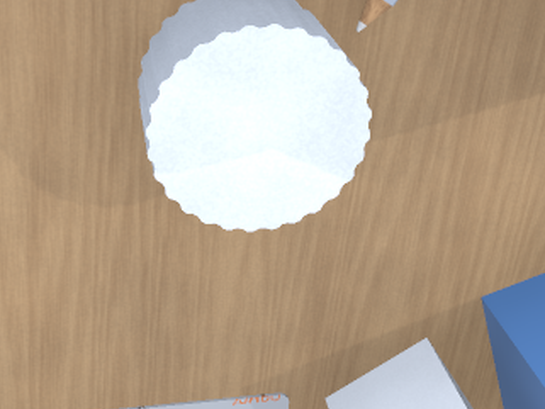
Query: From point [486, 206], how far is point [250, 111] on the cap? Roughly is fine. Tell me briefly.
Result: Straight line: 3 in.
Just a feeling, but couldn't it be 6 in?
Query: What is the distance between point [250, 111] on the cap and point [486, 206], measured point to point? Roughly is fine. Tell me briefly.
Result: Around 3 in, point to point.
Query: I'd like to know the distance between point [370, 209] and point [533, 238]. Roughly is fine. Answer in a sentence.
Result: I get 2 in.
